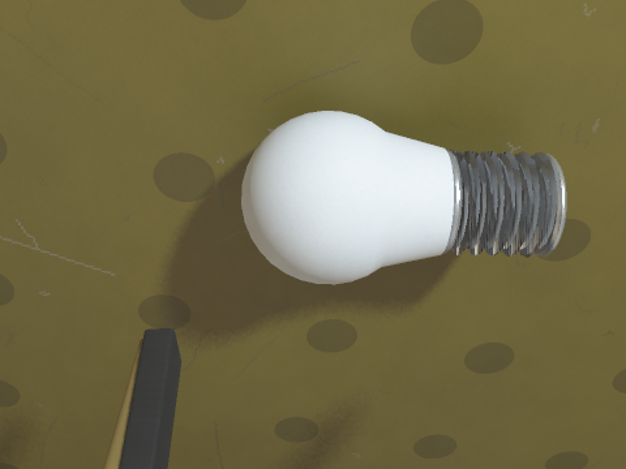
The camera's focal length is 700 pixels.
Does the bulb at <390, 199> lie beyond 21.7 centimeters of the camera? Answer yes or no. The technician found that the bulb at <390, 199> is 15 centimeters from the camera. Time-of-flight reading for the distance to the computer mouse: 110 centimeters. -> No.
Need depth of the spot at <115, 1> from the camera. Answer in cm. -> About 15.3 centimeters.
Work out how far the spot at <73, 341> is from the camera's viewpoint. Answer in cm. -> About 22.9 centimeters.
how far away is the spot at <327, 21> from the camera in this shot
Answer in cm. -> About 15.8 centimeters.
